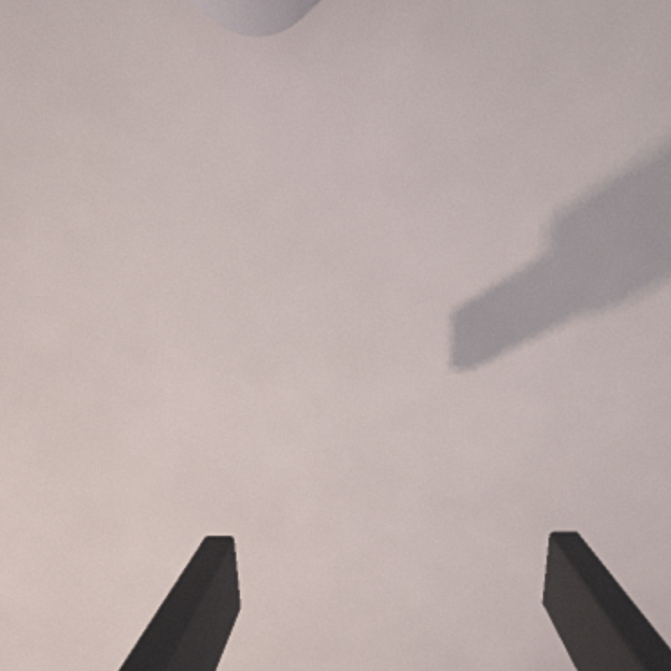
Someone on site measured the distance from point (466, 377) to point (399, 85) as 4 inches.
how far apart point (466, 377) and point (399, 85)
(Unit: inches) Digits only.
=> 4
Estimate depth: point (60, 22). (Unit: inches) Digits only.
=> 6.5
